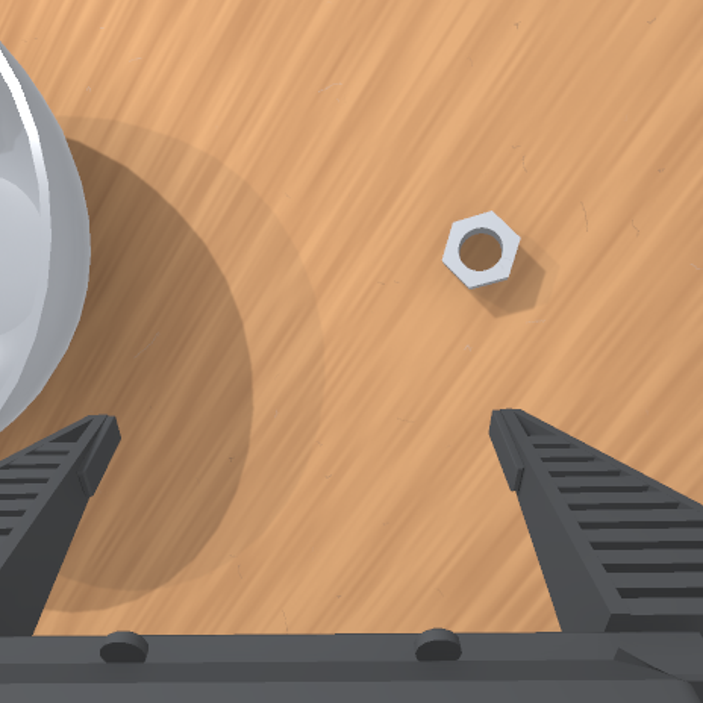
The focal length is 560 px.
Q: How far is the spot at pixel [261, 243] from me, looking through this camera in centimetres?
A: 18.8 cm
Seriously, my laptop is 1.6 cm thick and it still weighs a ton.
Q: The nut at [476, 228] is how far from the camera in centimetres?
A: 16.3 cm
